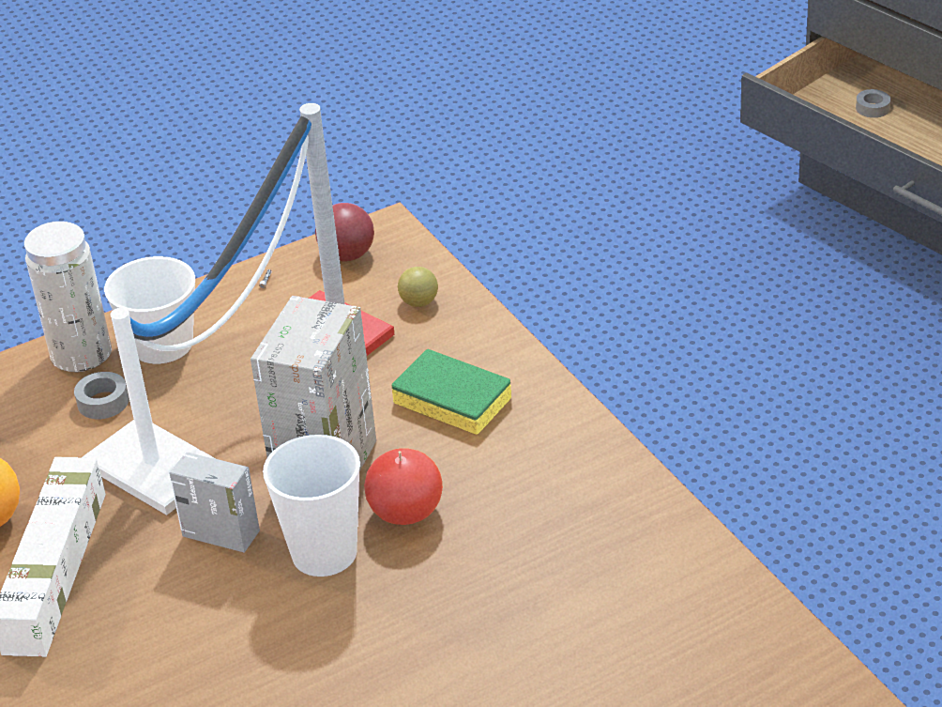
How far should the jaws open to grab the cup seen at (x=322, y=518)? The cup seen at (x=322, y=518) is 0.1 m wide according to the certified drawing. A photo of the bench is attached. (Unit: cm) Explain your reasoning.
Real size = 10.0 cm (from the question)
So the width is 10.0 cm.
